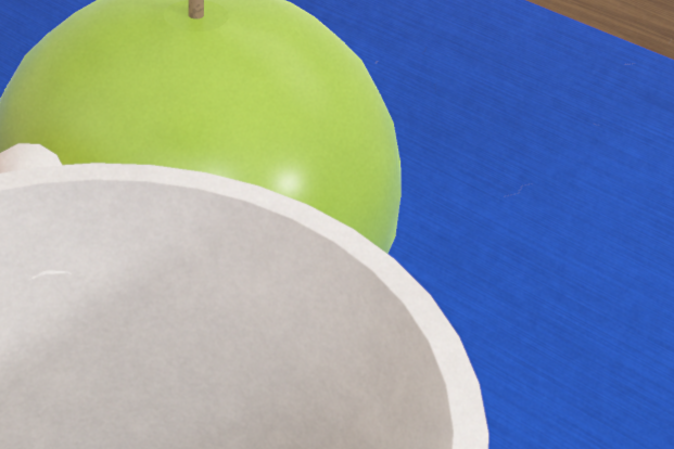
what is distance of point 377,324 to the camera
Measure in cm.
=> about 12.9 centimeters
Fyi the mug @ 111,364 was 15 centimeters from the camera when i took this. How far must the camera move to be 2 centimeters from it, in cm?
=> 13 centimeters
